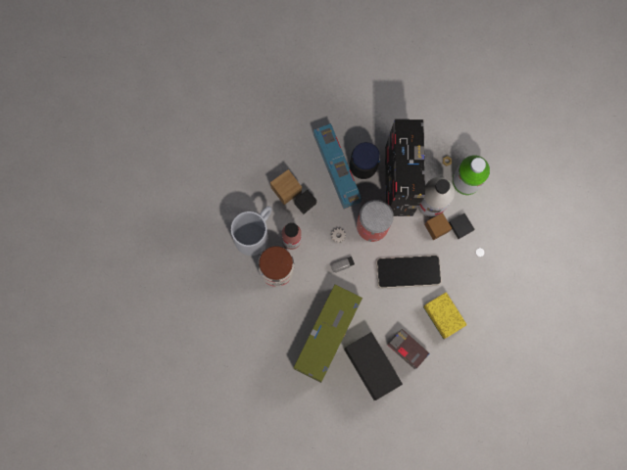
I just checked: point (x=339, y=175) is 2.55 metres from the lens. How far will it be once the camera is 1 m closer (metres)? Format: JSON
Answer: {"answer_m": 1.55}
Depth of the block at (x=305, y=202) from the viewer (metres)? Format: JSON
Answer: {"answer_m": 2.54}
